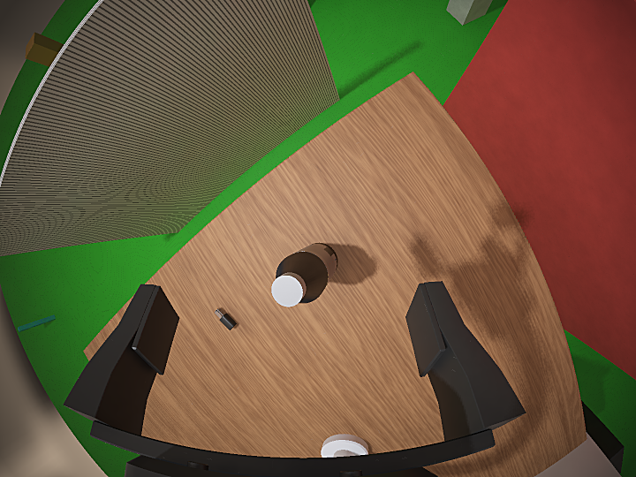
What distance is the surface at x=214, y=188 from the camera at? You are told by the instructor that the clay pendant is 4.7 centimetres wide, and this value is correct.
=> 120.5 centimetres.
